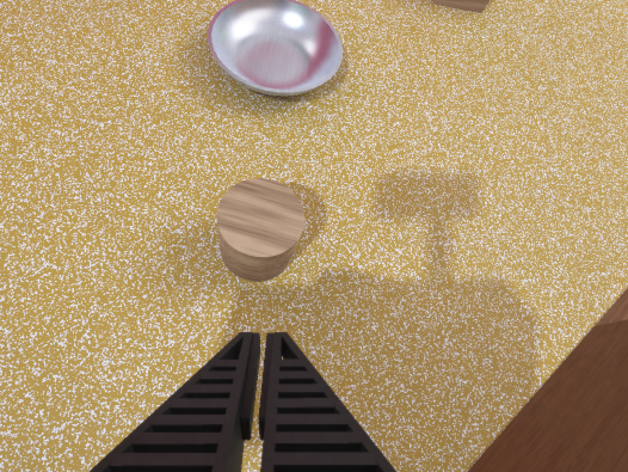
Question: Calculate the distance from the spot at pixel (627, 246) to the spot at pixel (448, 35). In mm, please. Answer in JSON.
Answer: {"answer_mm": 239}

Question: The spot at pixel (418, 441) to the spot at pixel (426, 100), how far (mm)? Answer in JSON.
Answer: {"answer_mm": 257}

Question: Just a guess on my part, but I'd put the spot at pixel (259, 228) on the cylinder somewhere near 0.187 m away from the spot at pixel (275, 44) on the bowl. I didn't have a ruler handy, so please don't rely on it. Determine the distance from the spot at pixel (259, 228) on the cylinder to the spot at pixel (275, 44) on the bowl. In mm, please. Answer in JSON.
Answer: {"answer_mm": 193}

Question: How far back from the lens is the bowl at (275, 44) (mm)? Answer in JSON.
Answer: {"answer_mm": 307}

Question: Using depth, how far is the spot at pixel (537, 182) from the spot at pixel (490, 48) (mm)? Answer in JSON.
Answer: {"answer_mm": 150}

